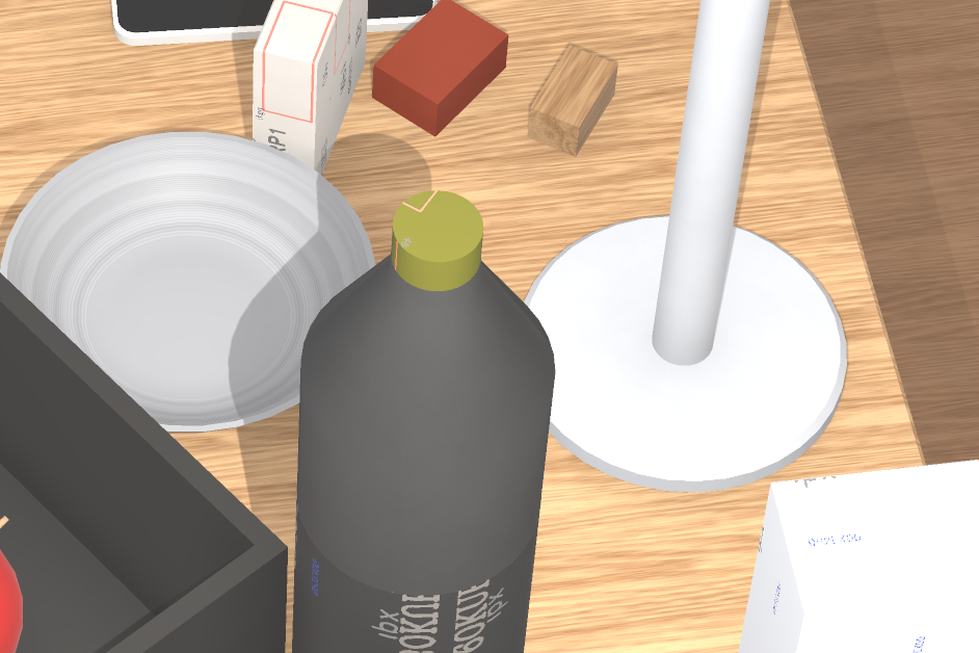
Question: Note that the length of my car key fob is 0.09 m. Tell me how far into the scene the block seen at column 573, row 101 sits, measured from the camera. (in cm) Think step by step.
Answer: True size ≈ 4.4 cm
Endpoints: (546, 143), (599, 58)
Size in pixels = √((599 - 546)² + (143 - 58)²) = 100 px
Focal length ≈ 4170 px
Depth = focal length × true size / size in pixels = 4170 × 4.4 / 100 = 183.5 cm
